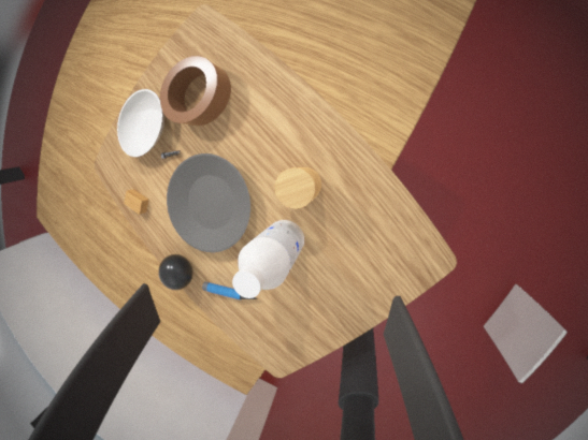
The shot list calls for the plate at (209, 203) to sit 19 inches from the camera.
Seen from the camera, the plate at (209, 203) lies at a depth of 16.1 inches.
